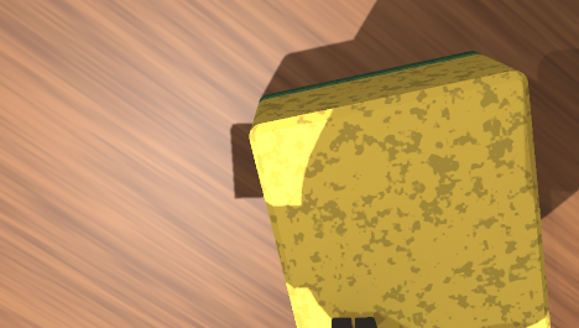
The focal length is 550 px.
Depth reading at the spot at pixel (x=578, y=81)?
16.7 cm
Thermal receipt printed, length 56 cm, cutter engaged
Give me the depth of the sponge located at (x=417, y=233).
14.4 cm
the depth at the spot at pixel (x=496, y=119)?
13.3 cm
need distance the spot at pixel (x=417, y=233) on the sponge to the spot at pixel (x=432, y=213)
0.7 cm
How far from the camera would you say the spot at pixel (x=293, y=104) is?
14.8 cm
